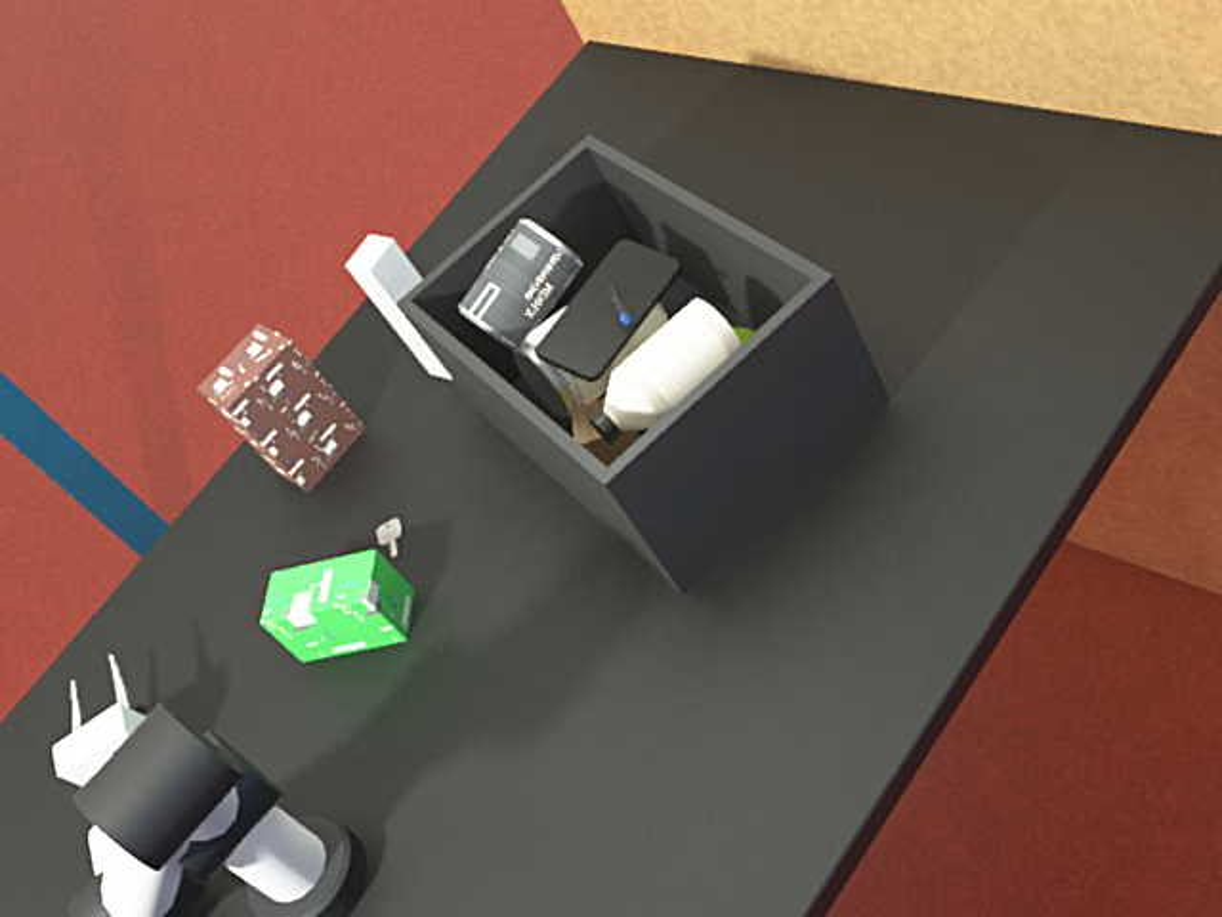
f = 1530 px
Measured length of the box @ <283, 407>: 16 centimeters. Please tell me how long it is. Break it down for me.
Physical size = 16.0 cm (given)
No estimate is needed, so the answer is 16.0 cm.
